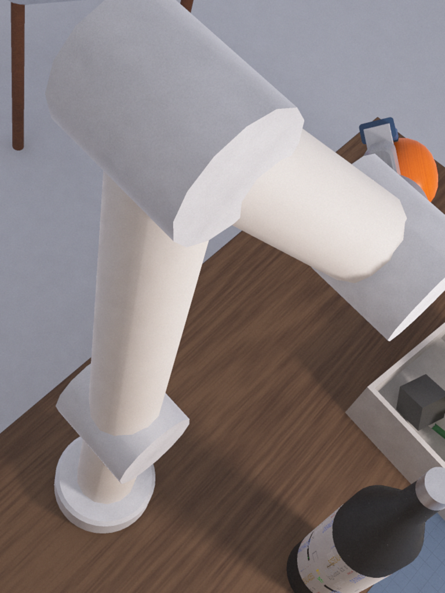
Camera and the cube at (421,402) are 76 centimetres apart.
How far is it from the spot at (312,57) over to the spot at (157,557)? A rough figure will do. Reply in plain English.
The segment joining the spot at (312,57) and the spot at (157,557) has a length of 151 centimetres.
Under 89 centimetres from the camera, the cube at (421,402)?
Yep
